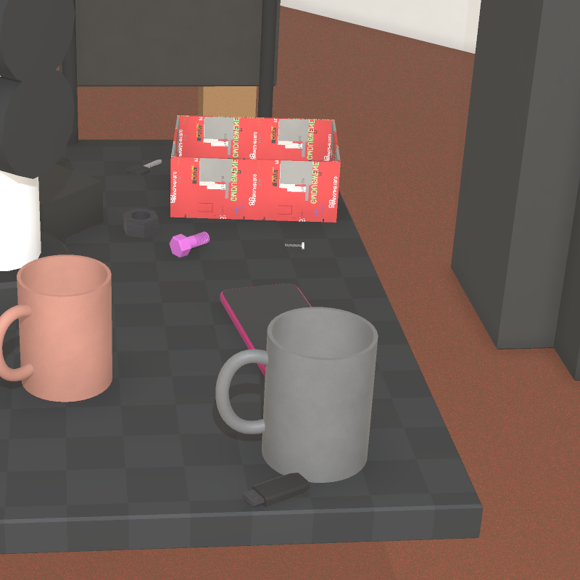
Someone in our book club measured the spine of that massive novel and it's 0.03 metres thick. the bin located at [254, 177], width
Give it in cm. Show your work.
Depth ≈ 140.0 cm
Endpoints: (171, 165), (339, 171)
Apparent size = √((339 − 171)² + (171 − 165)²) = 168 px
Focal length ≈ 1390 px
Actual size = depth × apparent size ÷ focal length = 140.0 × 168 ÷ 1390 = 16.9 cm
